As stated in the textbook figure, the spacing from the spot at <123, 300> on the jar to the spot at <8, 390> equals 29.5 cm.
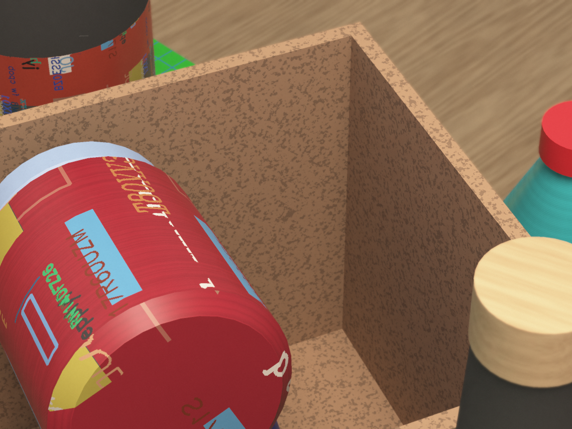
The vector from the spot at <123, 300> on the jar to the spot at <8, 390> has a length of 29.5 cm.
